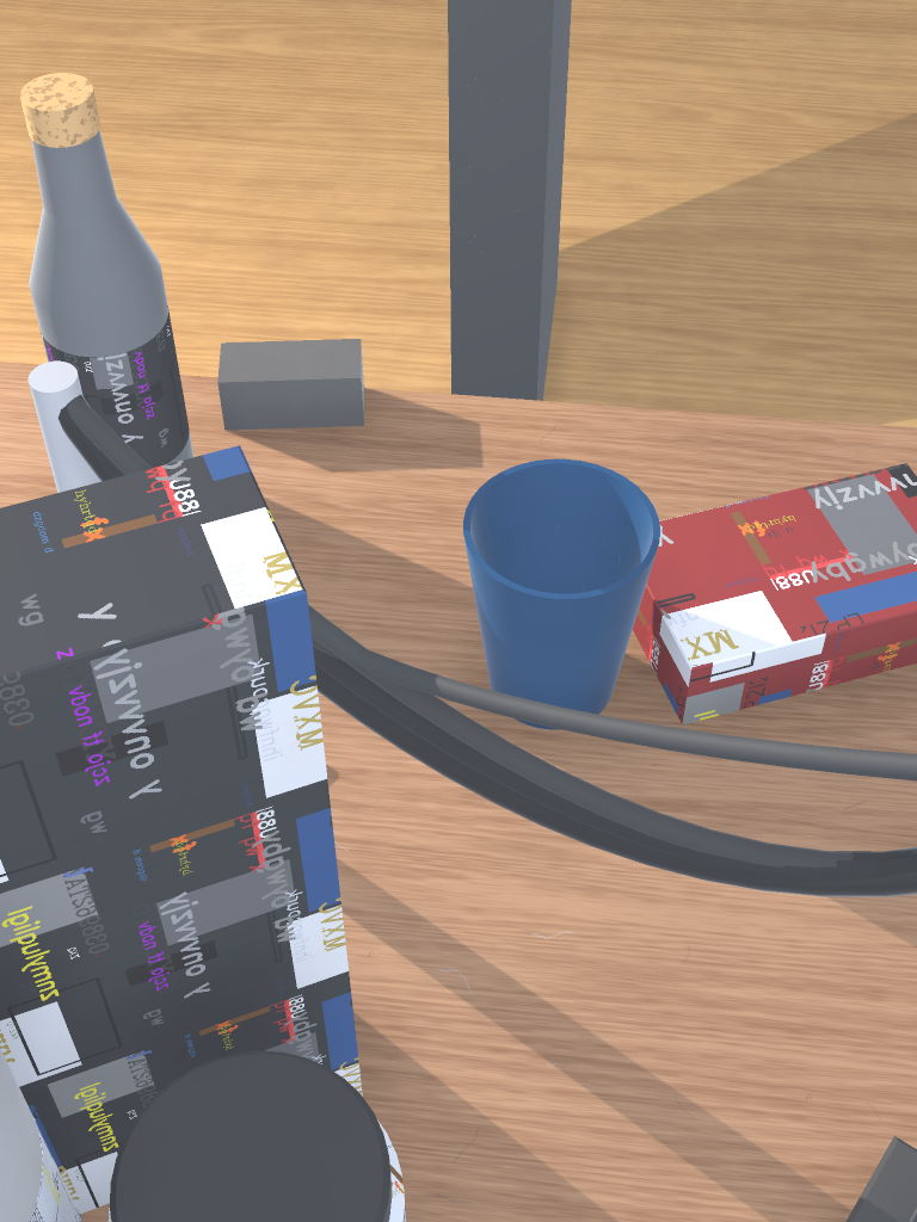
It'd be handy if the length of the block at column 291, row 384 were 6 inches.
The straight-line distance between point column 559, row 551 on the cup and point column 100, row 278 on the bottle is 9 inches.
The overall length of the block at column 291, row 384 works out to 3 inches.
